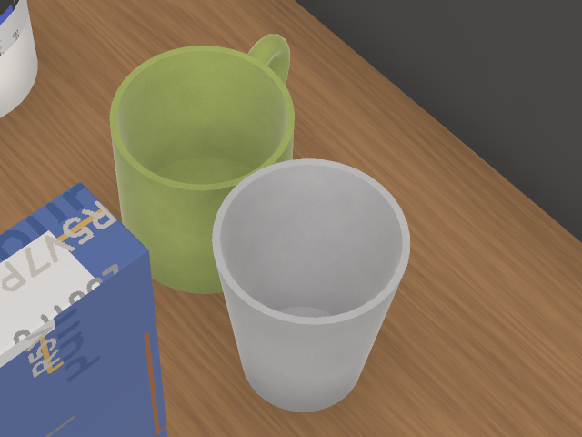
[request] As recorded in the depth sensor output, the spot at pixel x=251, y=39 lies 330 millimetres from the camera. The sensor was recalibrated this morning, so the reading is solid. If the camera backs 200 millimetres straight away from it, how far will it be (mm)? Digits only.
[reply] 530
